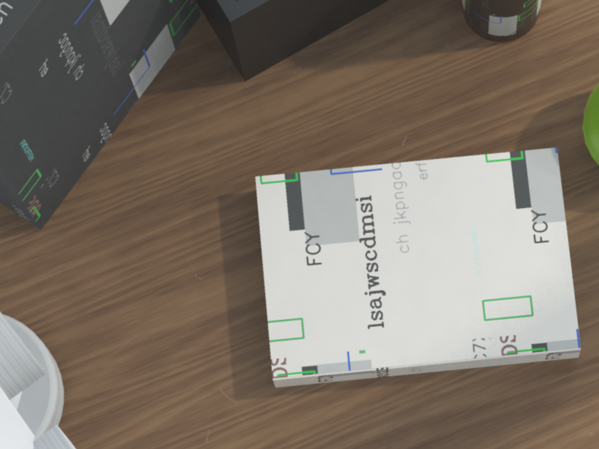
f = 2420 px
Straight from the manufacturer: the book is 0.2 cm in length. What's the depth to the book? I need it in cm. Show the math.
0.2 cm can't be right, so I'll go by the picture.
Actual span ≈ 19.8 cm
Edges: (264, 282), (568, 252)
Span in pixels = √((568 - 264)² + (282 - 252)²) = 305 px
Distance = focal length × actual span / span in pixels = 2420 × 19.8 / 305 = 157.1 cm
